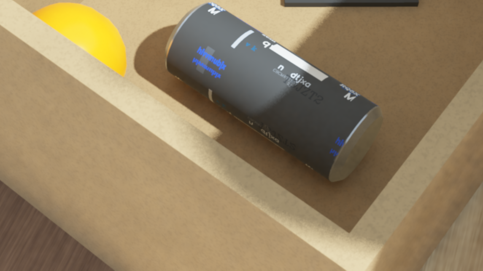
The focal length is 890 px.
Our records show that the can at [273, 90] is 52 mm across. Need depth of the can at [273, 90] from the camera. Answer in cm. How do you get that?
Actual size ≈ 5.2 cm (as stated)
Edge pixels: (247, 125), (295, 53)
Size in the image = √((295 − 247)² + (125 − 53)²) = 87 px
Distance = focal length × actual size / size in the image = 890 × 5.2 / 87 = 53.2 cm
